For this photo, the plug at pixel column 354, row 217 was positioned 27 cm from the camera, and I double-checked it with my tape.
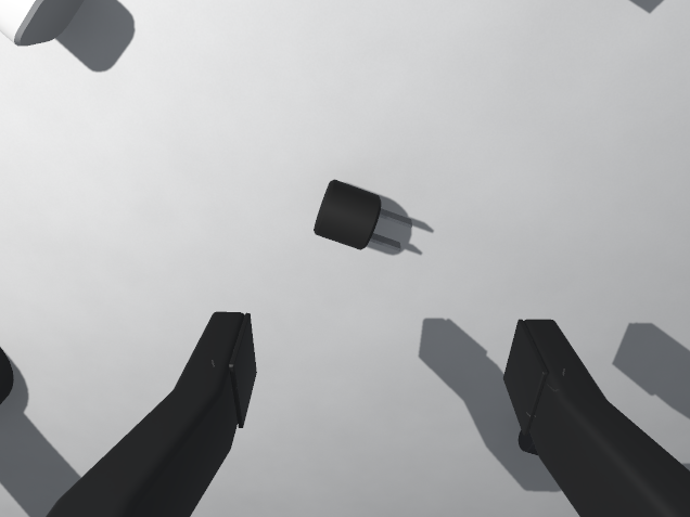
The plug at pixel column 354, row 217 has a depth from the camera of 27 cm.
